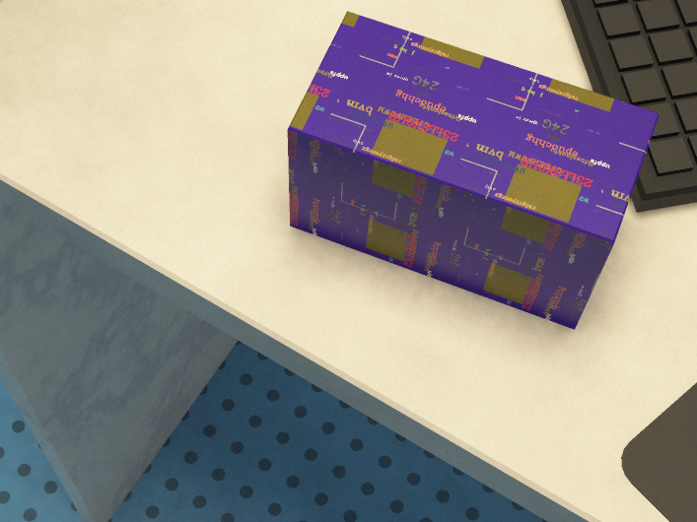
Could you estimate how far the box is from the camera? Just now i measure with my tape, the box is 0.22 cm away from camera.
0.22 cm can't be right. It looks like about 47.9 cm.
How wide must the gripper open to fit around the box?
13.1 cm
